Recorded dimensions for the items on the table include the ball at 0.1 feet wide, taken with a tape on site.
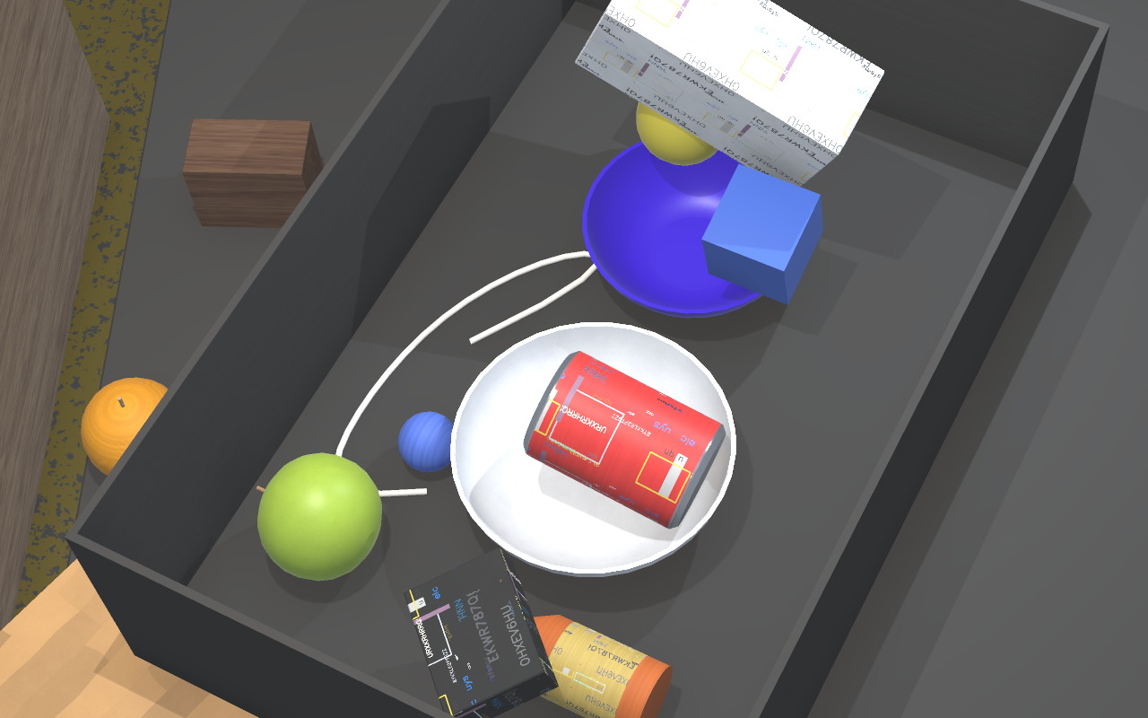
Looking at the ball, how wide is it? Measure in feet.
0.1 feet

